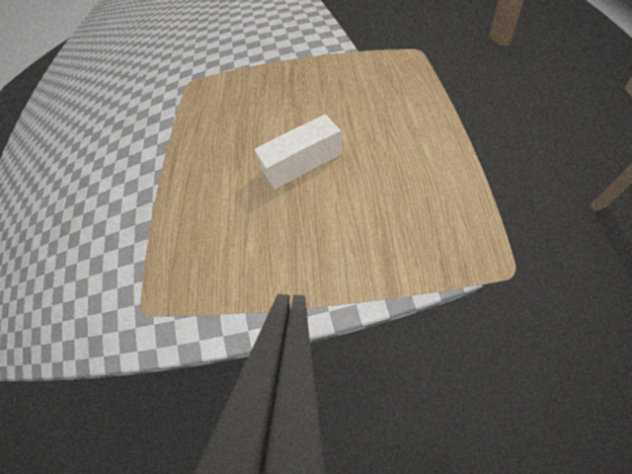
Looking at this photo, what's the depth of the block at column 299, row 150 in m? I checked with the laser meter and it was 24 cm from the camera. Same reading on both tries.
0.24
